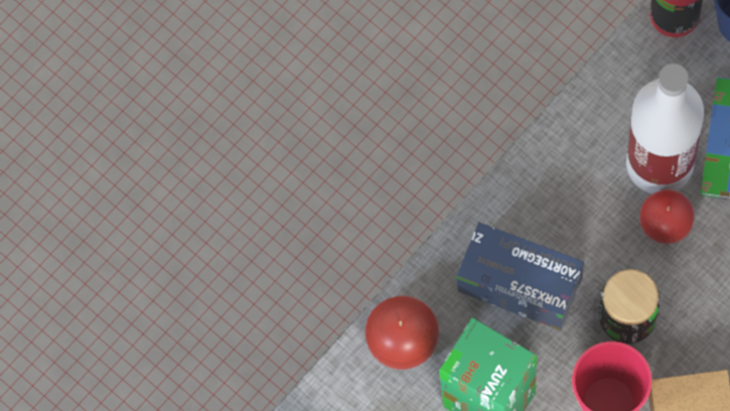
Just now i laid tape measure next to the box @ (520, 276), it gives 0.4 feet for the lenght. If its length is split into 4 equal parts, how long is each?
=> 0.1 feet
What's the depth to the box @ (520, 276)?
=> 10.2 feet
